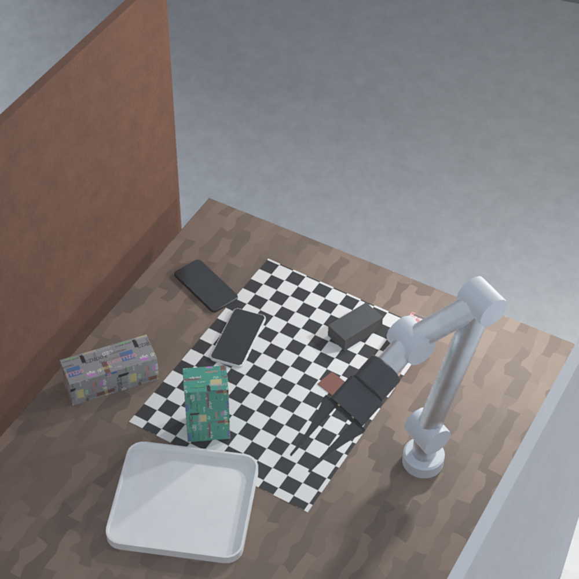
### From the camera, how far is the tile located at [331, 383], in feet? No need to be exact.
around 10ft

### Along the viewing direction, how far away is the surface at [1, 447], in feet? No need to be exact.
around 9ft

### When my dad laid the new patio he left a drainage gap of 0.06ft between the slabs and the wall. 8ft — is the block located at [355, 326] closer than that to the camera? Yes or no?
no

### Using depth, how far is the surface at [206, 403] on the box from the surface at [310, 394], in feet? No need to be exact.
around 1ft

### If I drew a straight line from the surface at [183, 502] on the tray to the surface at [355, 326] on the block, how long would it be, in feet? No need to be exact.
around 2ft

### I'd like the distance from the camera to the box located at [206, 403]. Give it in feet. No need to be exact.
around 9ft

